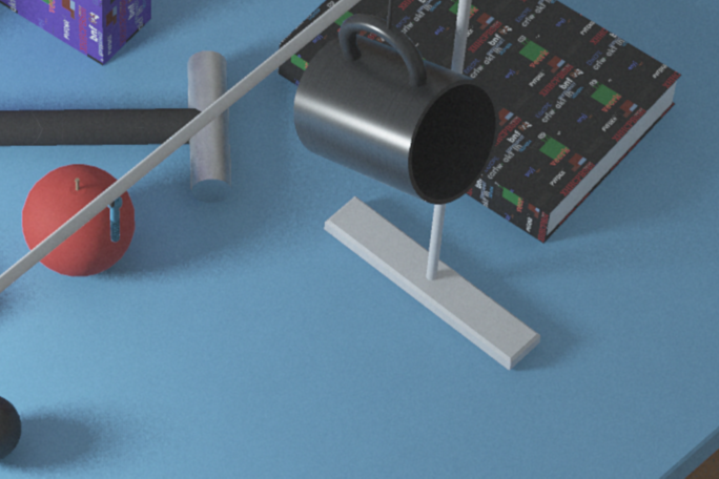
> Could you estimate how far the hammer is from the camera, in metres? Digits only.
2.07
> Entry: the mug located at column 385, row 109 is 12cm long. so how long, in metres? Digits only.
0.12
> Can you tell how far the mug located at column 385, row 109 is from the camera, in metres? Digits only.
1.77
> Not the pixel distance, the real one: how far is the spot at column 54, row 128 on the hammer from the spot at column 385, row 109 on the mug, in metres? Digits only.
0.39
